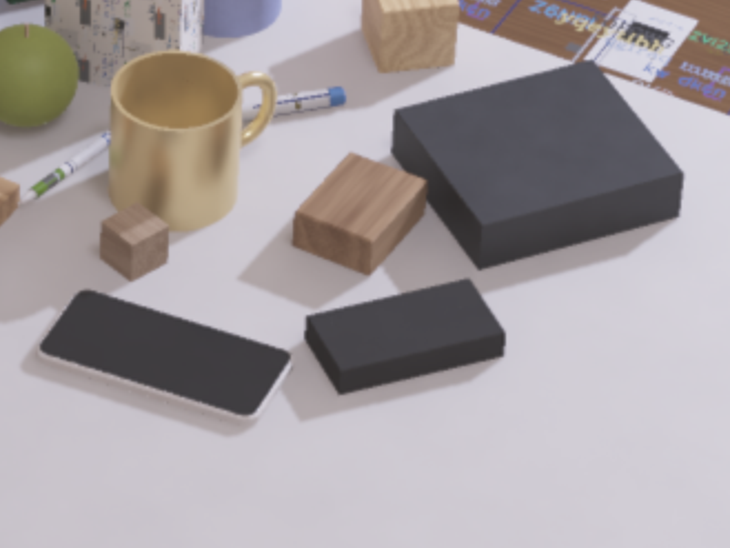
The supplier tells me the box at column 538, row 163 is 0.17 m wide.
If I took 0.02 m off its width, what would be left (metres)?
It works out to 0.15 m.
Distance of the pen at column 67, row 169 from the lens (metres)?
3.9 m from the camera.
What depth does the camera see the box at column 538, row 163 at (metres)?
The camera is 3.87 m from the box at column 538, row 163.
